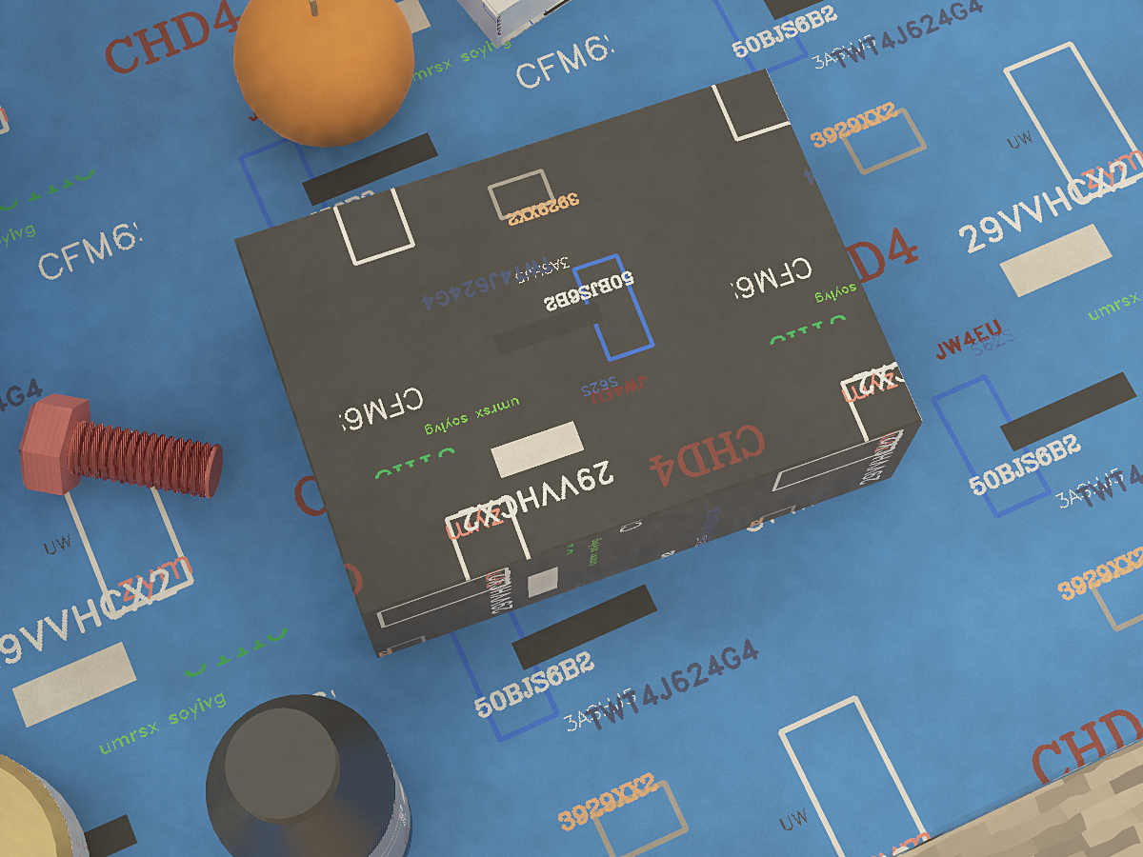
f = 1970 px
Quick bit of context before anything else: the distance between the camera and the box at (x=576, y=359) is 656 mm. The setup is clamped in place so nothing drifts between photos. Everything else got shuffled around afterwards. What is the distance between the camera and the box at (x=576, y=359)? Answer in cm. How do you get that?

Depth = 65.6 cm (your figure)
So the depth is 65.6 cm.
